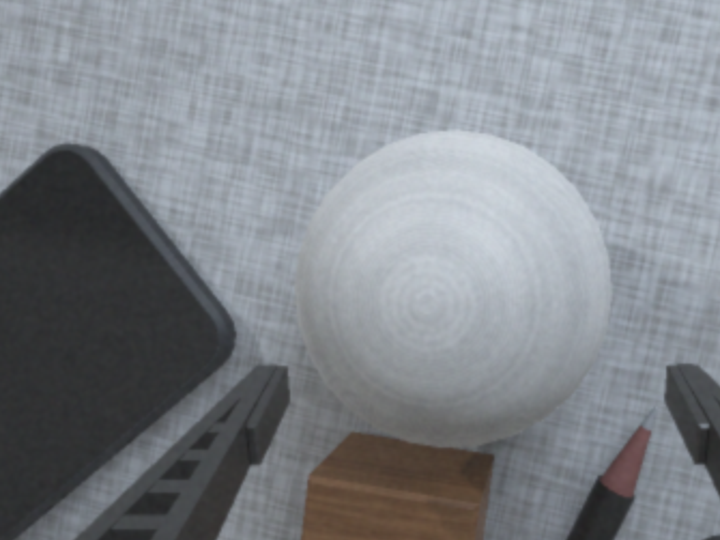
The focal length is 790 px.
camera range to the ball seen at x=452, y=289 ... 13.5 centimeters
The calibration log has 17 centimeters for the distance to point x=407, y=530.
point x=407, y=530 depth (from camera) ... 17 centimeters
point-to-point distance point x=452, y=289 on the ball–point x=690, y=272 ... 8.4 centimeters
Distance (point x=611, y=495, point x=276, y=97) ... 13.2 centimeters
